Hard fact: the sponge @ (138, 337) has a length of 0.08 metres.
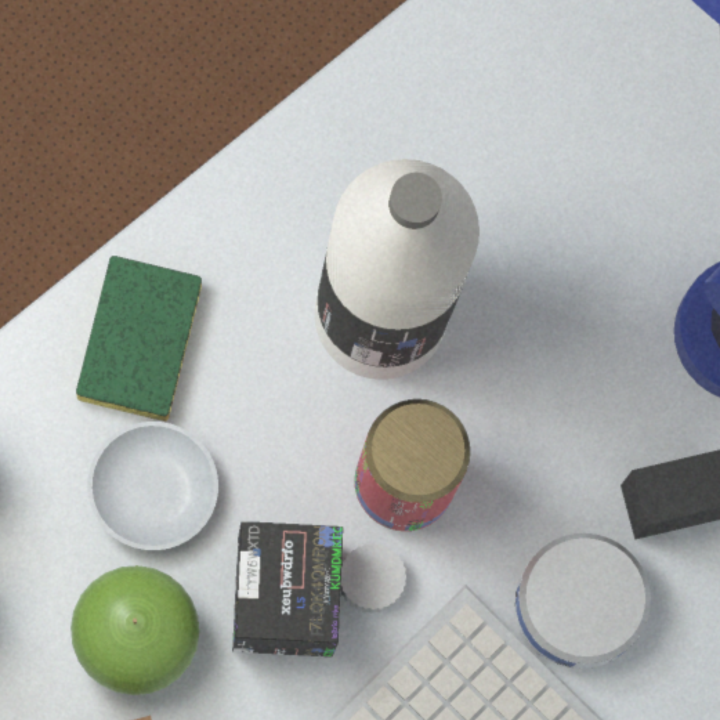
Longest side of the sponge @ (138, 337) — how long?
0.08 metres.
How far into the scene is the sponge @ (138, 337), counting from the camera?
1.89 metres.
